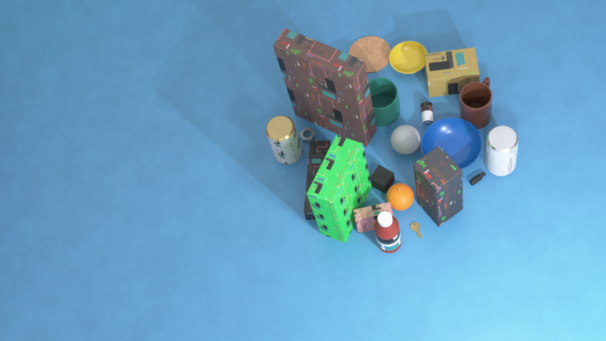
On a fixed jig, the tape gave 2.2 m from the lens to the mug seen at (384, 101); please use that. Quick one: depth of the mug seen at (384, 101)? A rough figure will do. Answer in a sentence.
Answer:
The camera is 2.2 m from the mug seen at (384, 101).
